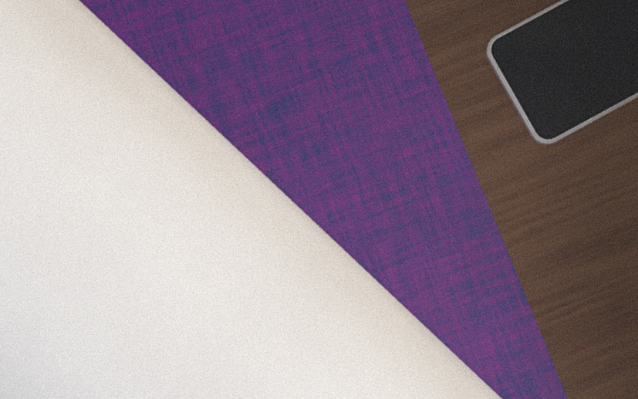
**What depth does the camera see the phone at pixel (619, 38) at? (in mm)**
976

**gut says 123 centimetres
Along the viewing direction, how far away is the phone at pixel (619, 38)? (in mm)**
976

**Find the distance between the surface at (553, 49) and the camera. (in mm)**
974

